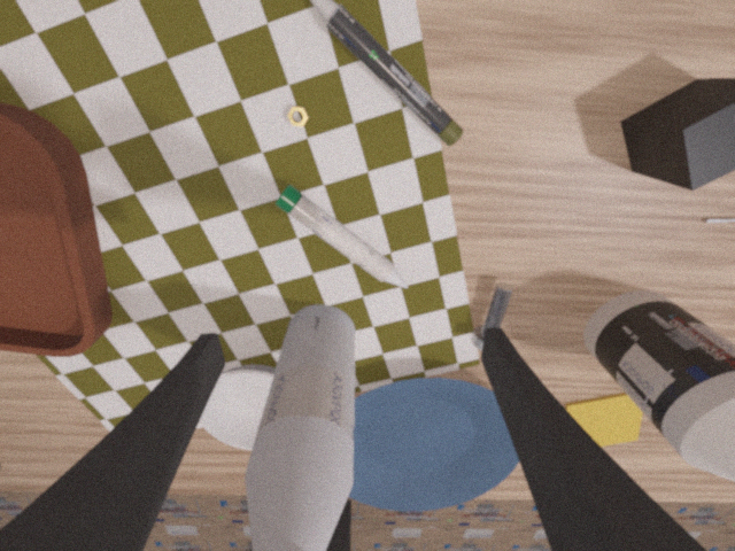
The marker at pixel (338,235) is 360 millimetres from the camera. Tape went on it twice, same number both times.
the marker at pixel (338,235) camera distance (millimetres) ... 360
